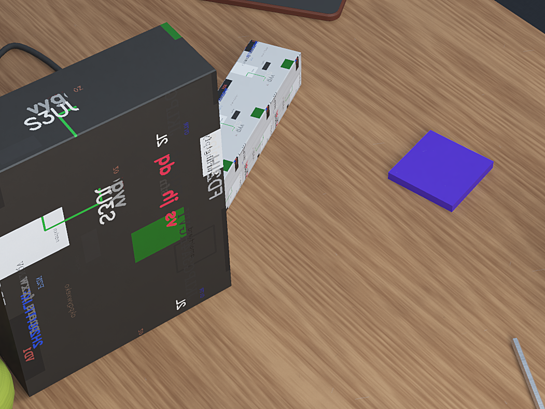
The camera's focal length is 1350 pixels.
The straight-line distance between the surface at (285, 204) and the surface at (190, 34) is 22.3 cm.
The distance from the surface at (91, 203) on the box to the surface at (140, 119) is 6.4 cm.
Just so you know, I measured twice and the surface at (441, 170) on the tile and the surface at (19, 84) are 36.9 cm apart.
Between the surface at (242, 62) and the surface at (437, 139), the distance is 17.3 cm.
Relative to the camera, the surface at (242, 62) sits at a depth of 111.6 cm.
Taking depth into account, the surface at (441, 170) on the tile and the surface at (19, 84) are 36.9 cm apart.
